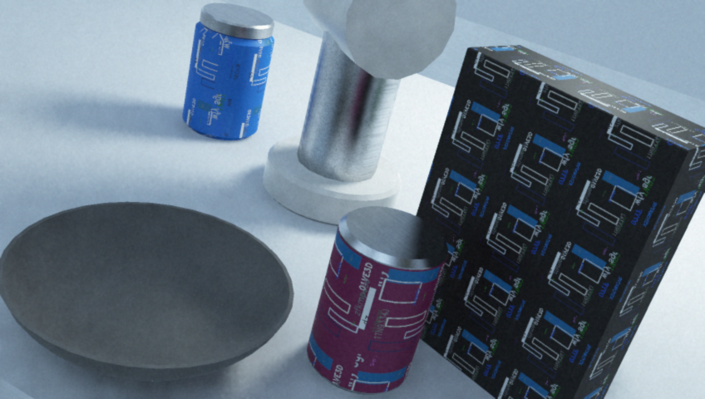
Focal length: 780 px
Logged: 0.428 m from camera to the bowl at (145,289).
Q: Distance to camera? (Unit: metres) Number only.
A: 0.428
